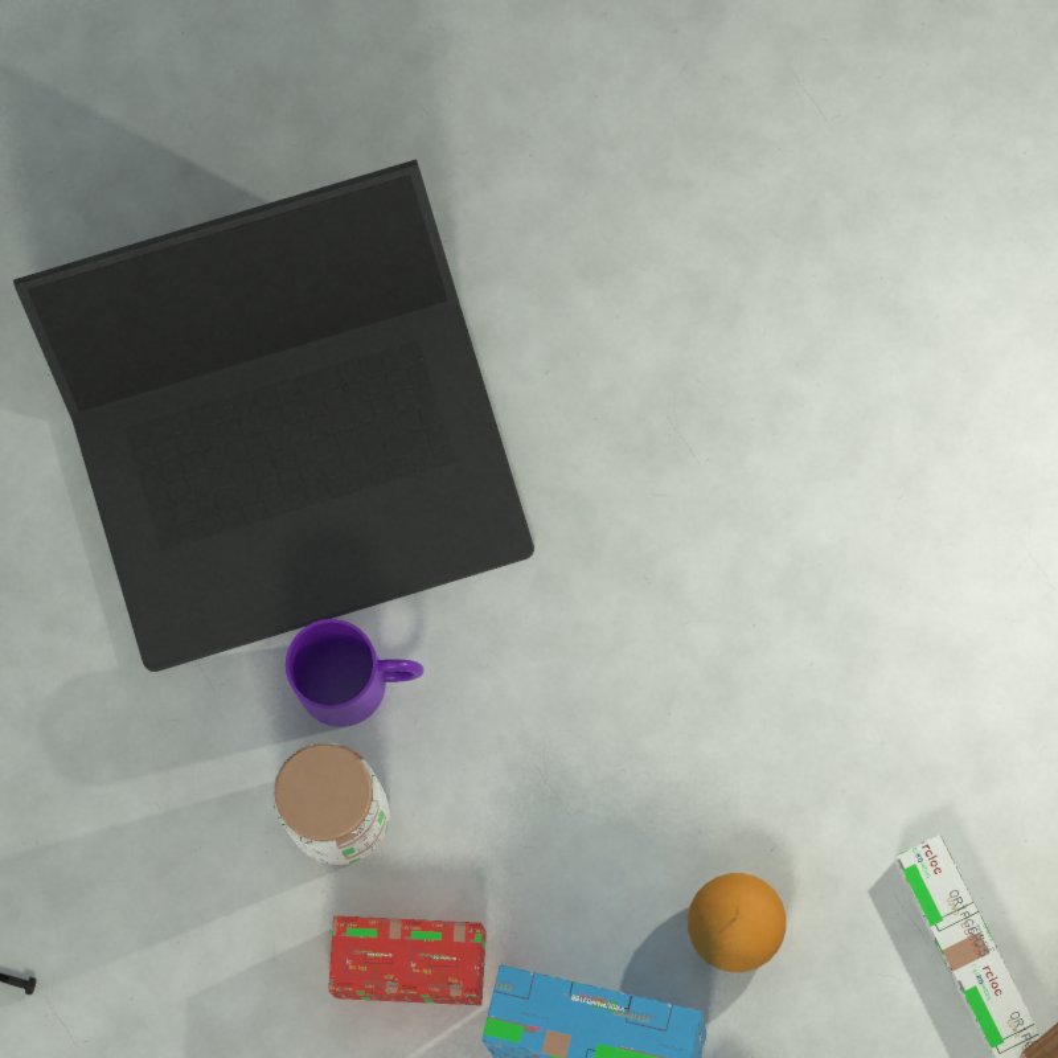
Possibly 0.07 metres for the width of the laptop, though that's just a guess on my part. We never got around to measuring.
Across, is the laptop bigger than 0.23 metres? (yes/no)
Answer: yes
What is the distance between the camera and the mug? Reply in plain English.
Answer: I'd say 4.65 metres.
